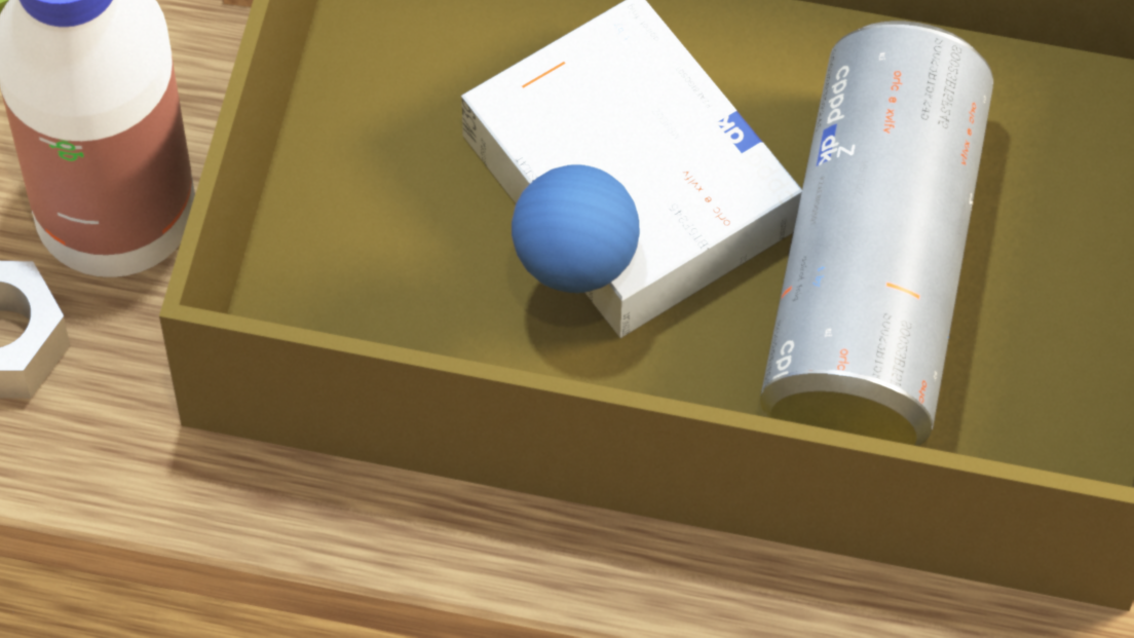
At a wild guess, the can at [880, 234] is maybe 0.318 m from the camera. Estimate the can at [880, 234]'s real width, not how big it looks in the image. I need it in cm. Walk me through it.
Depth ~ 110.6 cm
Edge pixels: (799, 211), (965, 243)
Apparent size = sqrt((965 - 799)**2 + (243 - 211)**2) = 169 px
Focal length ~ 3560 px
Actual size = depth * apparent size / focal length = 110.6 * 169 / 3560 = 5.3 cm
